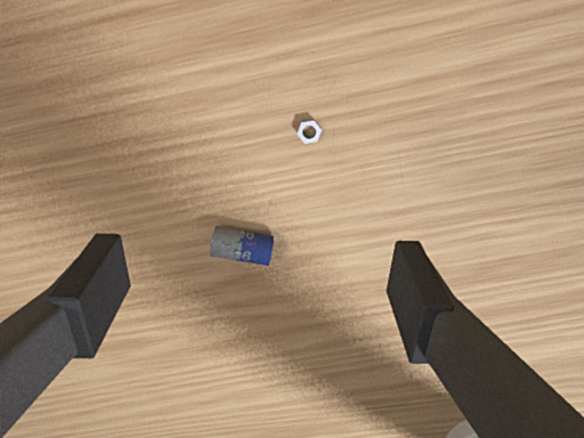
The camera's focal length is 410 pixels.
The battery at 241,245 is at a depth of 0.33 m.
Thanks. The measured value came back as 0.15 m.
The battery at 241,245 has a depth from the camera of 0.15 m.
